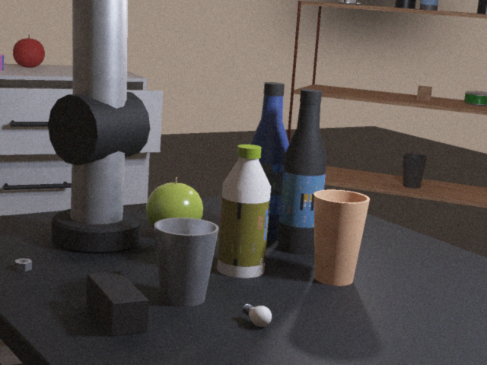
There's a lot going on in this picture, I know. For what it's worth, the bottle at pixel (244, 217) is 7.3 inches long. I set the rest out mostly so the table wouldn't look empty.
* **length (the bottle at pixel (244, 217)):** 7.3 inches
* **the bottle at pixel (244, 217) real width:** 2.6 inches
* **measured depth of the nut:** 45.8 inches
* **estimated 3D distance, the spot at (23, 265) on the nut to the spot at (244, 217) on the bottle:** 12.1 inches
